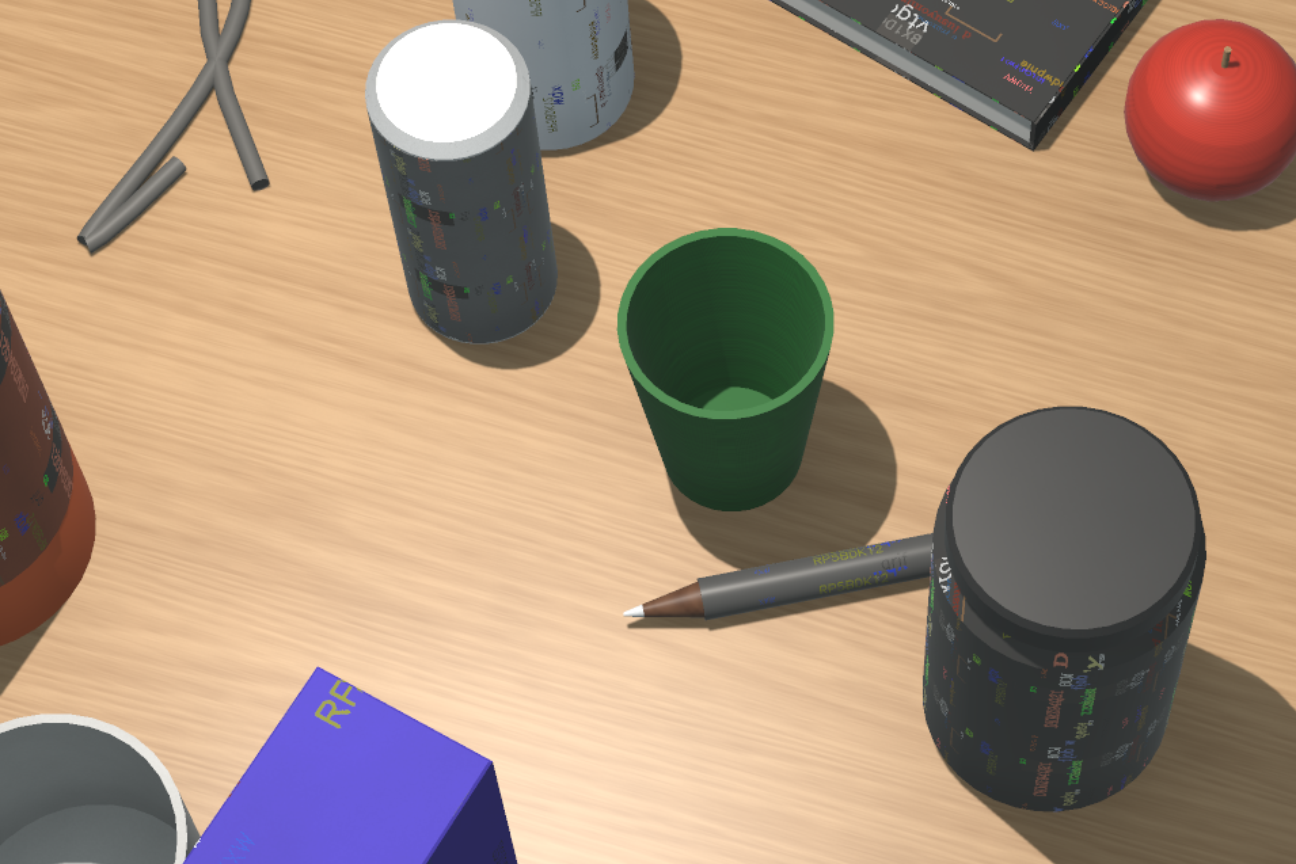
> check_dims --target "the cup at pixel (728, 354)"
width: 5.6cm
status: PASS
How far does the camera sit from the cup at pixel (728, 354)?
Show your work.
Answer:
Real size ≈ 5.6 cm, as given
Edge pixels: (641, 401), (833, 329)
Size in pixels = √((833 - 641)² + (401 - 329)²) = 205 px
Focal length ≈ 3390 px
Distance from the camera = focal length × real size / size in pixels = 3390 × 5.6 / 205 = 92.6 cm
